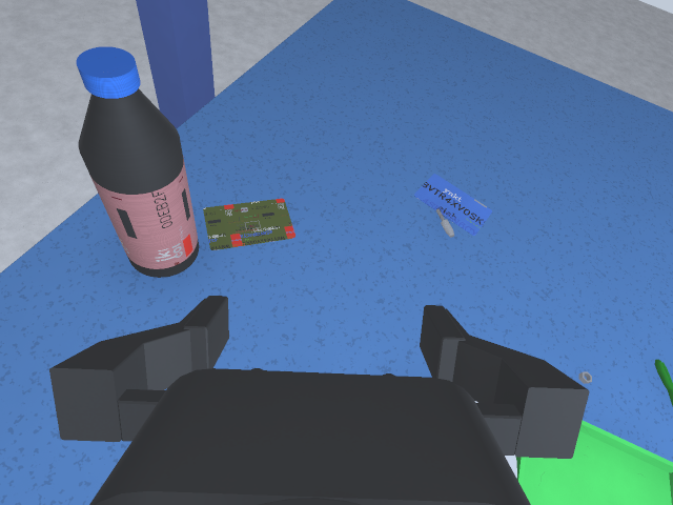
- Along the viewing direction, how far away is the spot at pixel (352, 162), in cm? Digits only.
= 49.3
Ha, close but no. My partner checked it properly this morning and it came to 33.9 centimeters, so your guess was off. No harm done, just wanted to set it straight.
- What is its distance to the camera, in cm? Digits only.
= 33.9
